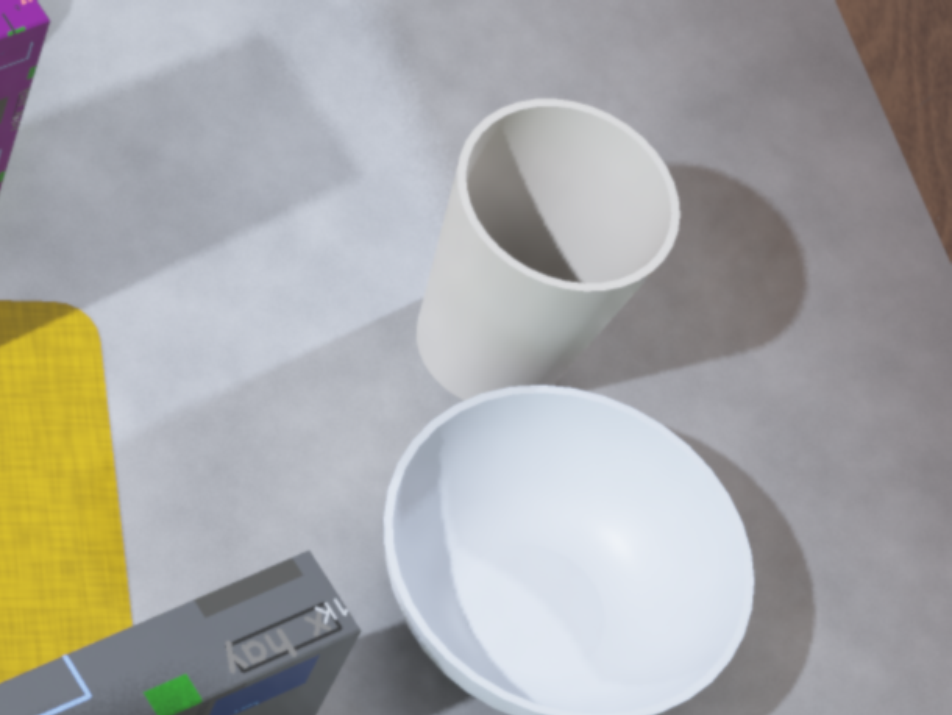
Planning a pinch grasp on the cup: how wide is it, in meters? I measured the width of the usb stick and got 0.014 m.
0.07
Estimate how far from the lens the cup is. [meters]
1.39
